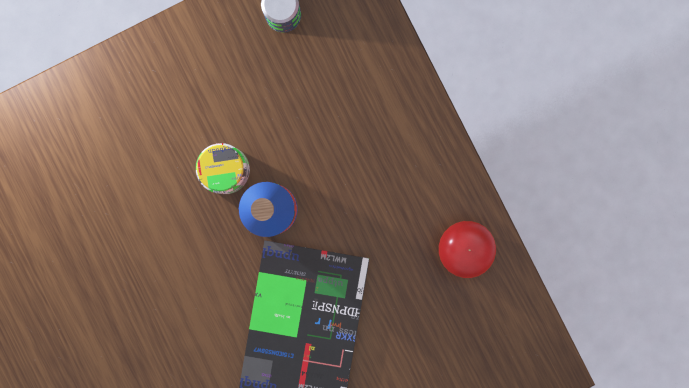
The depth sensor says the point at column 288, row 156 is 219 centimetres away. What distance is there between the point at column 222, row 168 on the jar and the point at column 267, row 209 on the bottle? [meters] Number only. 0.18
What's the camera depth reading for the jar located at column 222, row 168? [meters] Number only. 2.08
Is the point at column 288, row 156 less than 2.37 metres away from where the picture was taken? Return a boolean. True
